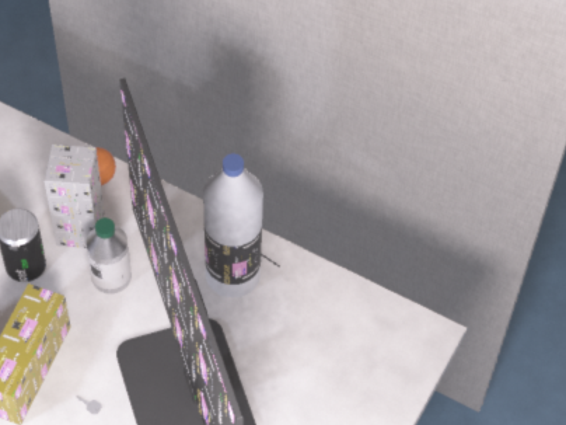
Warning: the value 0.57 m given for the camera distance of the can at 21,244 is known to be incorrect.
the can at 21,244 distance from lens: 2.24 m.
